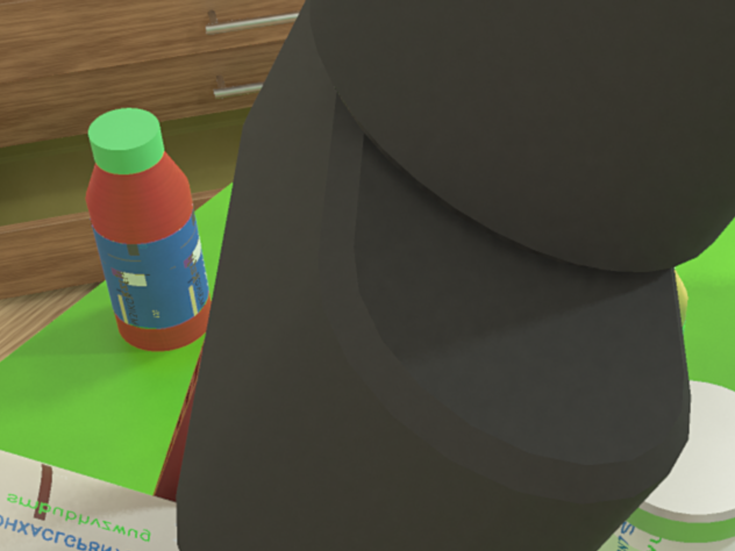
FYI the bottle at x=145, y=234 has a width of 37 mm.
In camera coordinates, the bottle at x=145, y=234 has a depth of 549 mm.
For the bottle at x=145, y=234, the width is 37 mm.
